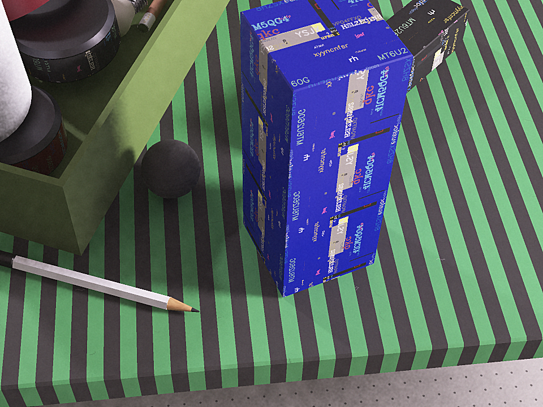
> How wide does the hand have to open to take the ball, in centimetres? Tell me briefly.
The ball: about 4.1 cm.
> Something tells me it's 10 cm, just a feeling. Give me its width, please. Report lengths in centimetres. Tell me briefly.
The ball: about 4.1 cm.
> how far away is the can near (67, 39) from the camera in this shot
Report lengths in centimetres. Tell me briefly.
65.7 cm.
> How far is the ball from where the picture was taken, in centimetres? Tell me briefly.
Estimated at 60.5 cm.
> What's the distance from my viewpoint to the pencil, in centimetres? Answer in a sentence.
The depth is 57.8 cm.
